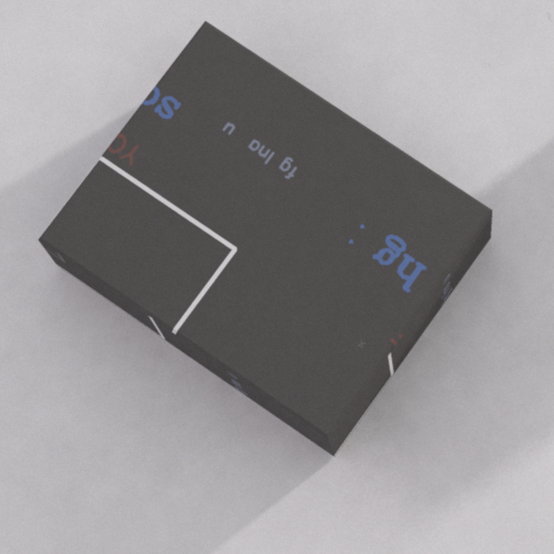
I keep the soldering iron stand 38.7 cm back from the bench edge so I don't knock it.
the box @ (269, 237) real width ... 9 cm
